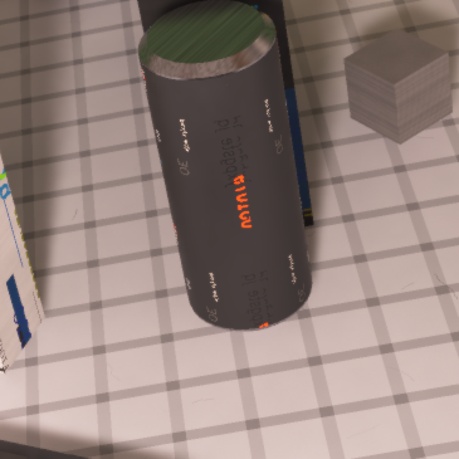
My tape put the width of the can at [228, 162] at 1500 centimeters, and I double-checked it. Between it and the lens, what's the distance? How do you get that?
1500 centimeters can't be right, so I'll go by the picture.
Physical size ≈ 5.1 cm
Endpoints: (164, 175), (293, 156)
Size in pixels = √((293 − 164)² + (175 − 156)²) = 130 px
Focal length ≈ 1610 px
Depth = focal length × physical size / size in pixels = 1610 × 5.1 / 130 = 63.2 cm
